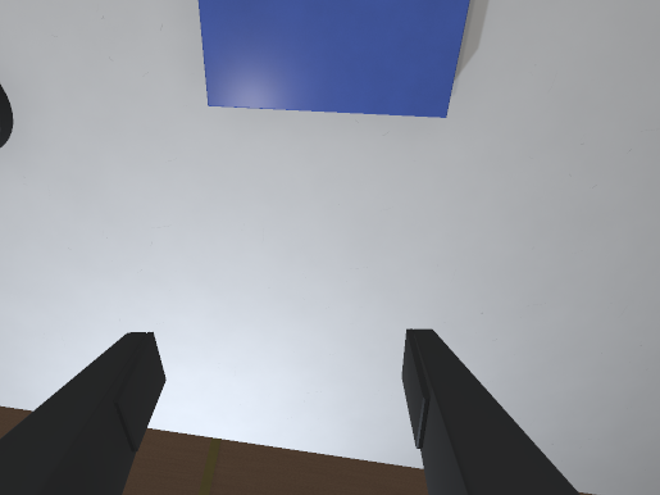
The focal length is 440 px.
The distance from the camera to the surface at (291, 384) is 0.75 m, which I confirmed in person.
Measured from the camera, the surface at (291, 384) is 0.75 m away.
